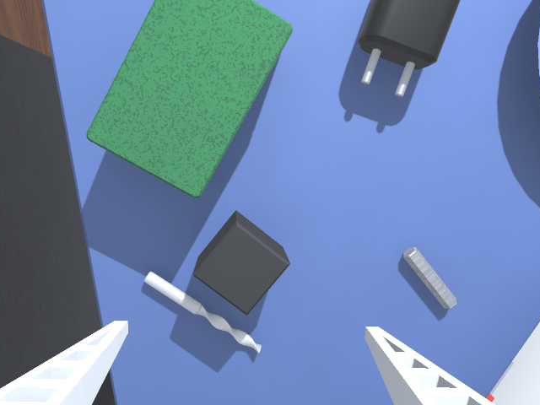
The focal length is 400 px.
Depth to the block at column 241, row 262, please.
About 0.196 m
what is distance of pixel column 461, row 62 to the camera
About 0.225 m
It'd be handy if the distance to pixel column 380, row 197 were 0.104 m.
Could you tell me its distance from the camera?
About 0.233 m
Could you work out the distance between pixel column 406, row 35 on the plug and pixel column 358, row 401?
About 0.211 m
